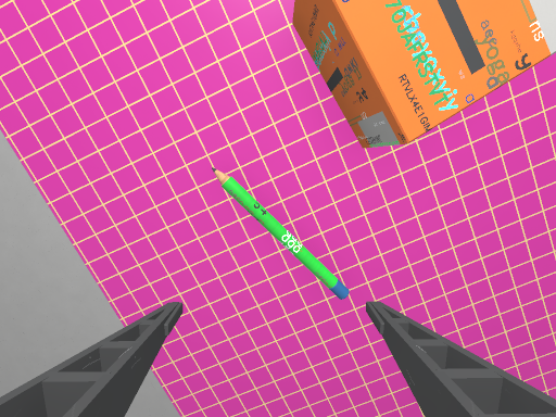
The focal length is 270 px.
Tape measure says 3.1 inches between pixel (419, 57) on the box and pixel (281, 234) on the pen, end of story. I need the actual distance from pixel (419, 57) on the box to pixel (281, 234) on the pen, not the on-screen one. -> 3.1 inches
